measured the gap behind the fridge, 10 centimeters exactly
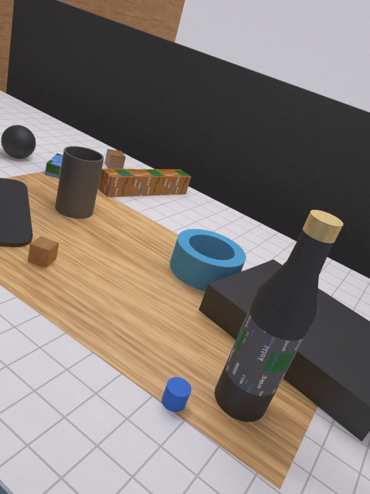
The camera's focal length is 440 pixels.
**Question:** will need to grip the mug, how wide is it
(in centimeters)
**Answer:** 6.3

